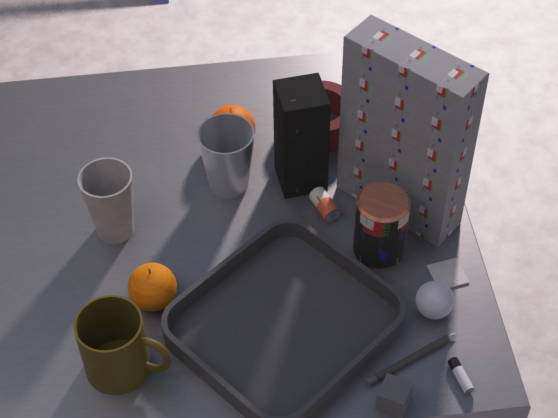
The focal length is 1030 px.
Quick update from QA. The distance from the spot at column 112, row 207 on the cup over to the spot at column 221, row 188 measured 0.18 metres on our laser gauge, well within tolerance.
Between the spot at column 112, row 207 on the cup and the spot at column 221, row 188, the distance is 0.18 metres.
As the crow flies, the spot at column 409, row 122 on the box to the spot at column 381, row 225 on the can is 0.14 metres.
